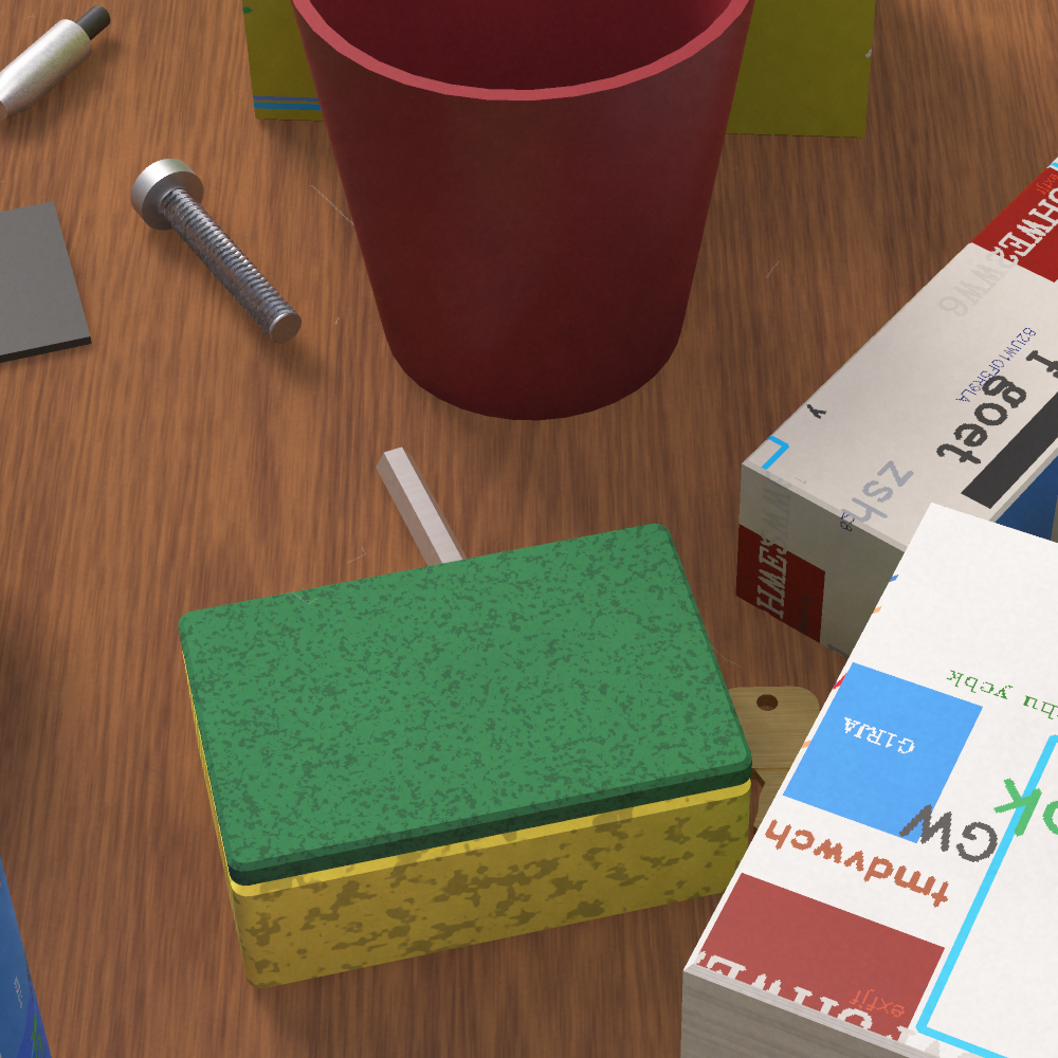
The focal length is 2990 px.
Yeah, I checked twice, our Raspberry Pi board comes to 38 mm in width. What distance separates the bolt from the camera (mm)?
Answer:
642
